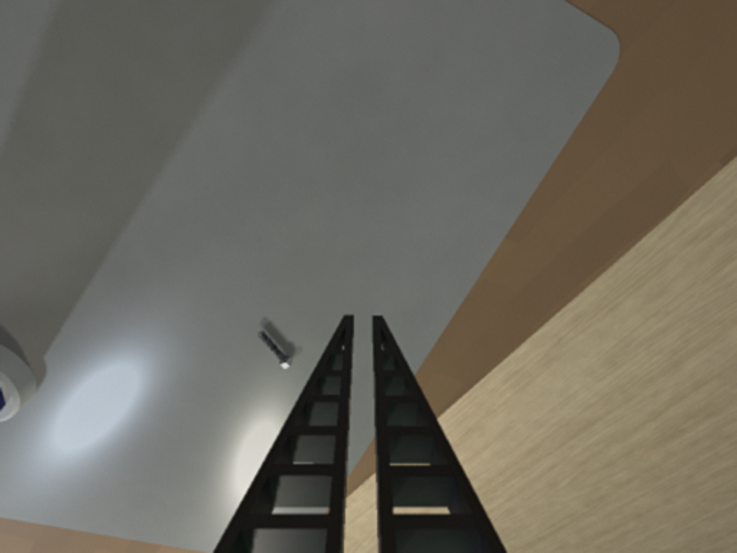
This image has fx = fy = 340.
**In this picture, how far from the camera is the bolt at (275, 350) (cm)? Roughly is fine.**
29

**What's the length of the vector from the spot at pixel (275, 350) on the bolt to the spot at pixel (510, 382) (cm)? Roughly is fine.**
108

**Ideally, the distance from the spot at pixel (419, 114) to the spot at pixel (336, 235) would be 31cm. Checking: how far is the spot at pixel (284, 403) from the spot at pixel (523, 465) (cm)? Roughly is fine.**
143

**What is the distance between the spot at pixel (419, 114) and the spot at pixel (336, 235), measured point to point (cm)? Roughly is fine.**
10

